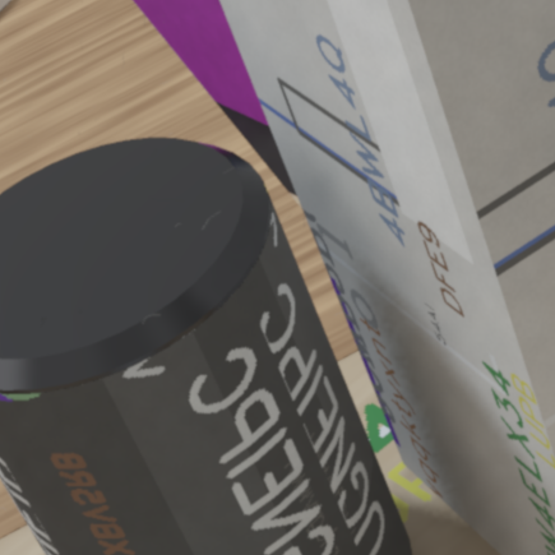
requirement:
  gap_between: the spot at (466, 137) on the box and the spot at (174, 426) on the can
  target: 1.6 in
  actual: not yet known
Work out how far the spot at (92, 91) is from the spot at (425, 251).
12.4 in
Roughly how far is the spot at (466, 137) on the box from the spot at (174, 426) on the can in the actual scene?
3.2 in
